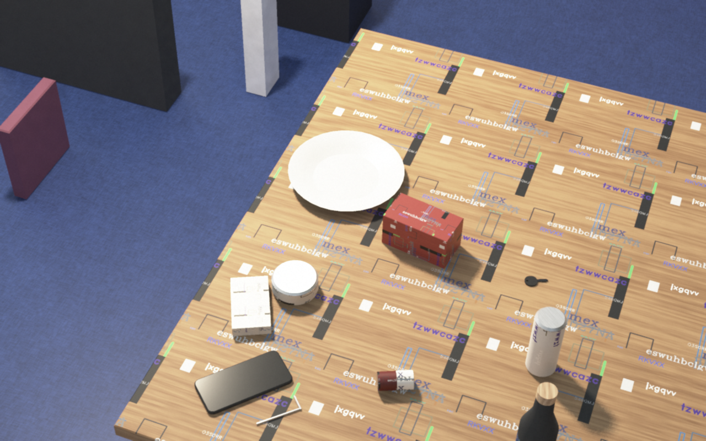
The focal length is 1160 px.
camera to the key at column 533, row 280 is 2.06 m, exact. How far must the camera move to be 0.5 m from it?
1.56 m.

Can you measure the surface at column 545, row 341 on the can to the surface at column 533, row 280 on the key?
0.23 m.

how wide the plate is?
0.22 m.

